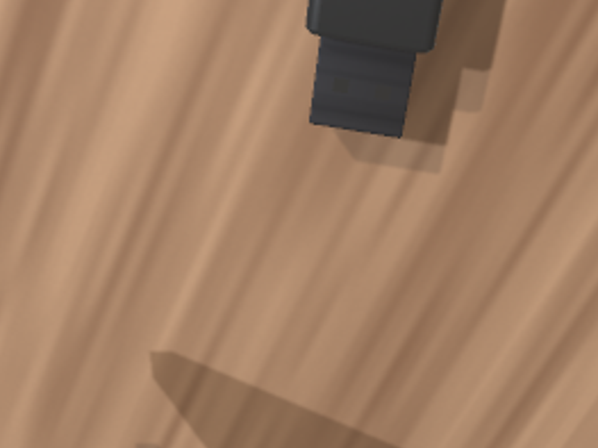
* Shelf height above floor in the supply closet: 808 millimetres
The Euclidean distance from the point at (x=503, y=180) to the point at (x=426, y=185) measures 11 millimetres.
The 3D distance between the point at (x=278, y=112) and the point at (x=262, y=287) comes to 27 millimetres.
